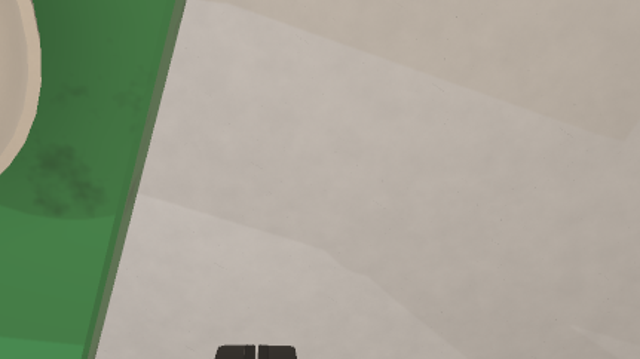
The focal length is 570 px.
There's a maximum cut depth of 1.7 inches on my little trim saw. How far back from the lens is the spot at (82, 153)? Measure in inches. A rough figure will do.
roughly 7 inches
